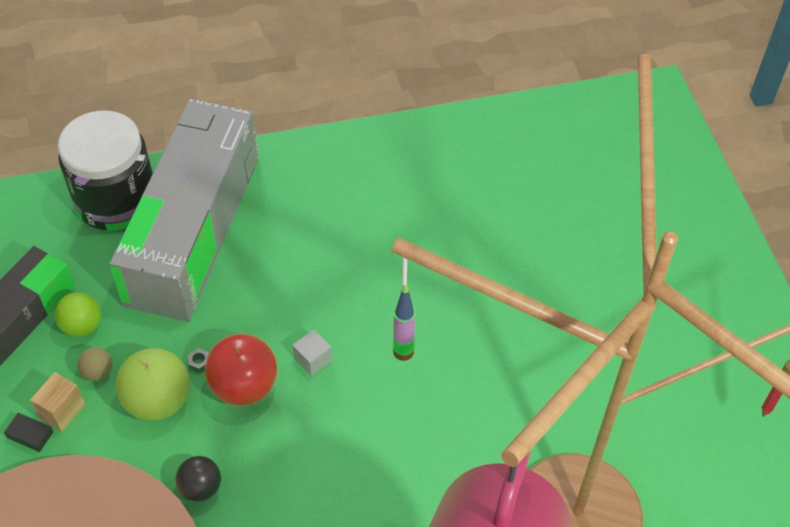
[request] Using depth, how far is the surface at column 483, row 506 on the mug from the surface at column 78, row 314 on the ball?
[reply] Approx. 21.6 in
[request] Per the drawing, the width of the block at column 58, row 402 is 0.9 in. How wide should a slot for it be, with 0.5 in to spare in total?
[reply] 1.4 in
